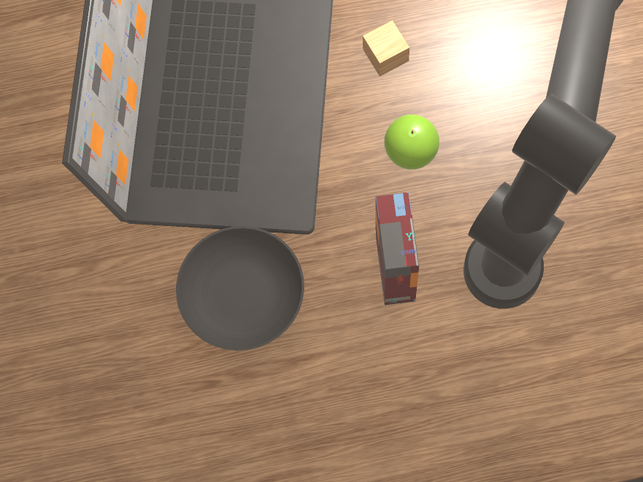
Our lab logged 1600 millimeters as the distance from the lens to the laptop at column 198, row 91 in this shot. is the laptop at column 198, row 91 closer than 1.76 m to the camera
yes
